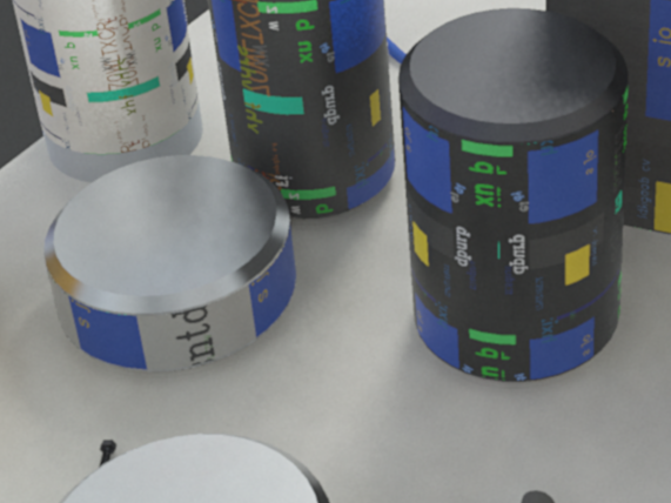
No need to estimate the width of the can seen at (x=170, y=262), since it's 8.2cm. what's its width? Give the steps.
True span = 8.2 cm (from the question)
So the width is 8.2 cm.
